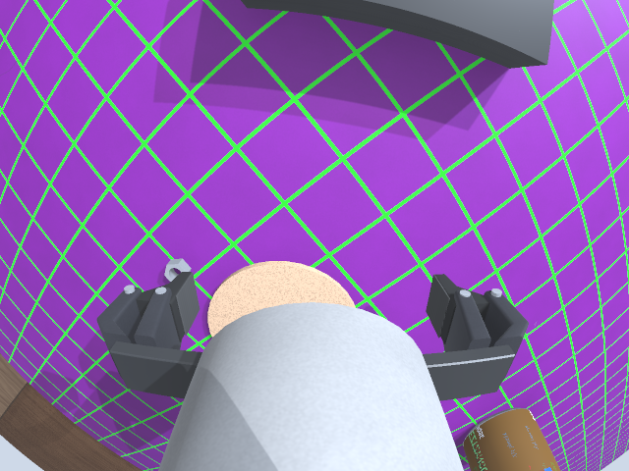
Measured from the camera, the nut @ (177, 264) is 16.3 cm away.
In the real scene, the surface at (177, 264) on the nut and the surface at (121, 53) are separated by 11.7 cm, point to point.
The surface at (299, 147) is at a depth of 14.5 cm.
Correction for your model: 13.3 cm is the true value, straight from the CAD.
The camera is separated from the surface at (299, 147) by 13.3 cm.
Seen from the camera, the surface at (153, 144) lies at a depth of 13.2 cm.
